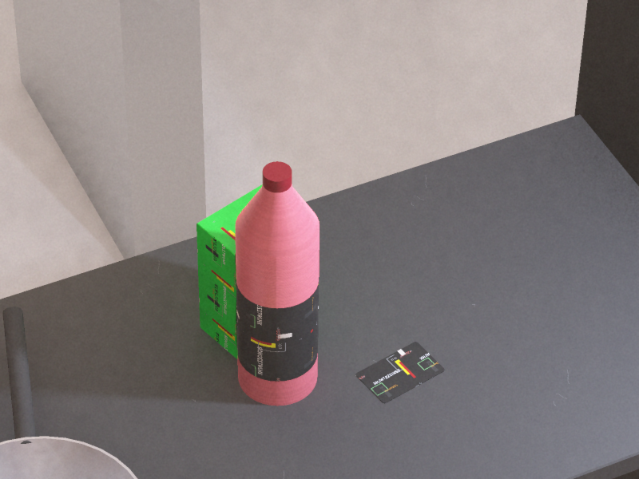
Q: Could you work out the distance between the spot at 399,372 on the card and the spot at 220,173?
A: around 5.4 ft
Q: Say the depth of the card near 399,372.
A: around 8.8 ft
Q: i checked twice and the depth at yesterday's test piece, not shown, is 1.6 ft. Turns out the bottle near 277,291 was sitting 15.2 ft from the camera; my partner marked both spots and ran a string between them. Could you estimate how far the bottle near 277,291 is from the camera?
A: 15.2 ft
